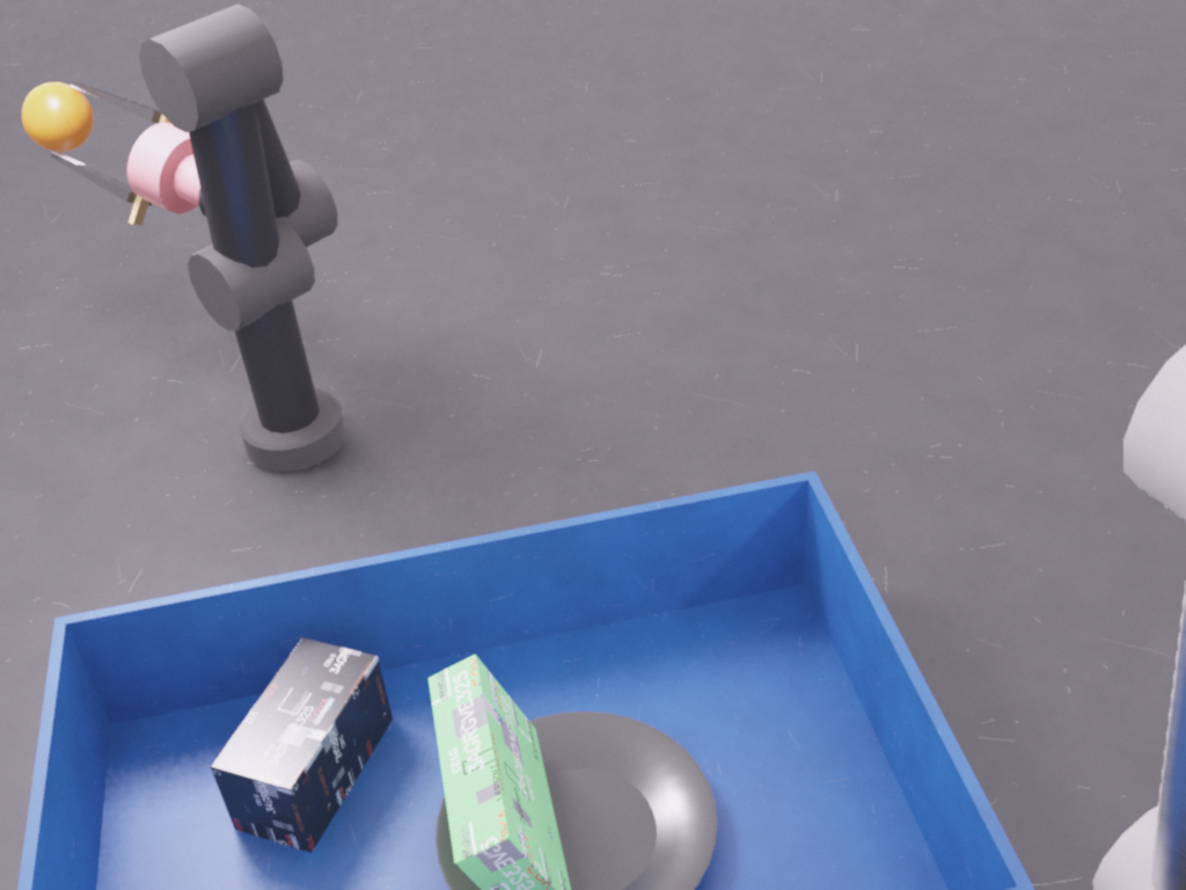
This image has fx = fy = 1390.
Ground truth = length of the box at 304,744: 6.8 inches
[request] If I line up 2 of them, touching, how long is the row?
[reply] 13.6 inches.
